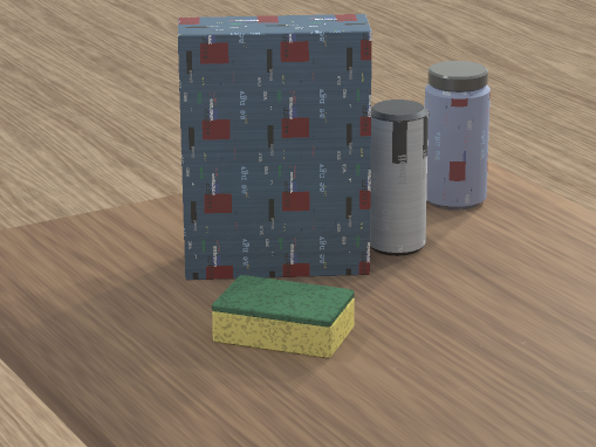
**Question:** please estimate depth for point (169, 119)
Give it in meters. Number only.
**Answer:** 4.61

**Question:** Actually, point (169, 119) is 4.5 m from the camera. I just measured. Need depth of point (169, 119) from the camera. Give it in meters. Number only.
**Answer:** 4.5

